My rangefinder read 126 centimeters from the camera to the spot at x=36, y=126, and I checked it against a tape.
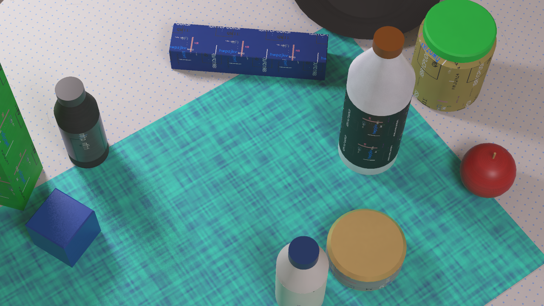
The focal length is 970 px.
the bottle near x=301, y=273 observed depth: 105 centimeters
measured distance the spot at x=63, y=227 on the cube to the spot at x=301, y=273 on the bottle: 29 centimeters
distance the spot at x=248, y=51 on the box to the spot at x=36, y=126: 29 centimeters
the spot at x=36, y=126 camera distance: 126 centimeters
